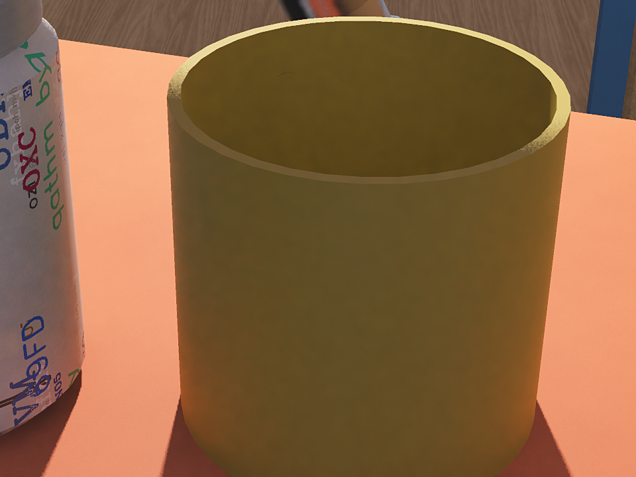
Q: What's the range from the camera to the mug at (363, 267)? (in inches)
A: 11
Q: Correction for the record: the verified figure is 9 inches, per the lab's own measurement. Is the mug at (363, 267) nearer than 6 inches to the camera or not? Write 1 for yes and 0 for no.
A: 0
